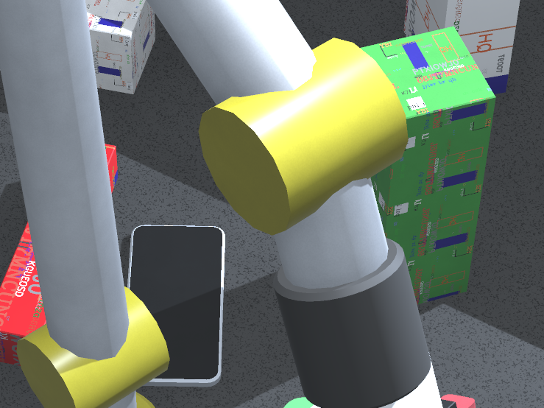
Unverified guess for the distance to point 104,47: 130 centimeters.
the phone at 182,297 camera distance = 145.2 centimeters
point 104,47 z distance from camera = 157.1 centimeters
